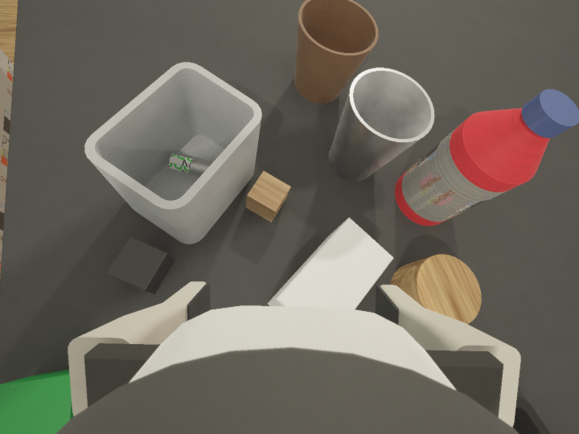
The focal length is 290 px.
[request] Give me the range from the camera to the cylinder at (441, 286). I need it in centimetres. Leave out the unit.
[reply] 24.9
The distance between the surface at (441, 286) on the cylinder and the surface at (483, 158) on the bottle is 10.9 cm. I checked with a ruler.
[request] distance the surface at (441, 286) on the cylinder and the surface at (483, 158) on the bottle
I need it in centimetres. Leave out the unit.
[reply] 10.9
